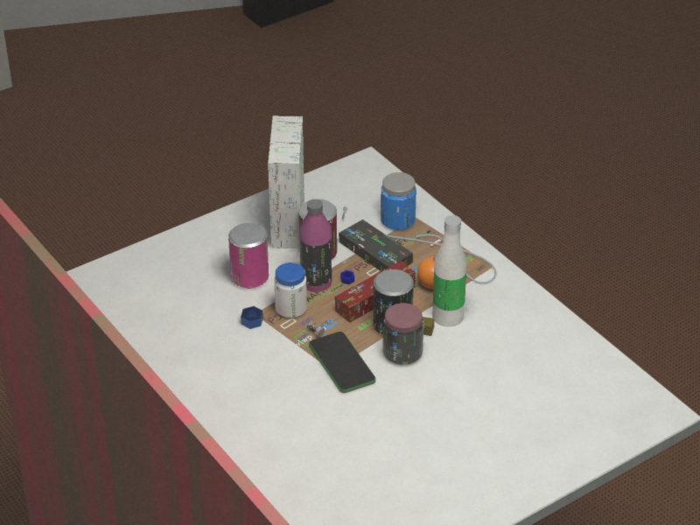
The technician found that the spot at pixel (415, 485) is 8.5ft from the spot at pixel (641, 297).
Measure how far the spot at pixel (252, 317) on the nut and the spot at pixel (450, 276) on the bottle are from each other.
1.8ft.
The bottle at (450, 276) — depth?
13.8ft.
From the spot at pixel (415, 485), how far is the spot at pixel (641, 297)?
8.5ft.
